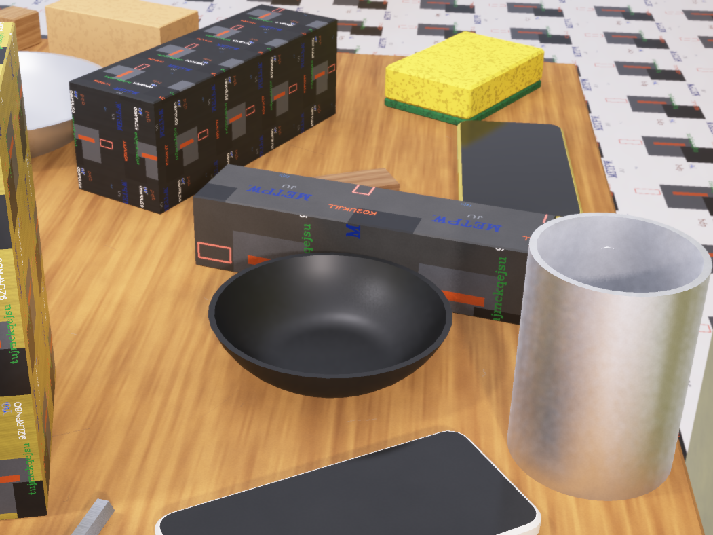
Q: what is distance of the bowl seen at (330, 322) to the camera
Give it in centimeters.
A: Close to 58.4 cm.
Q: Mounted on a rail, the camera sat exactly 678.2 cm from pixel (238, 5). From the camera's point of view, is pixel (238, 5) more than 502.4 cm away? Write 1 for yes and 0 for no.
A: 1
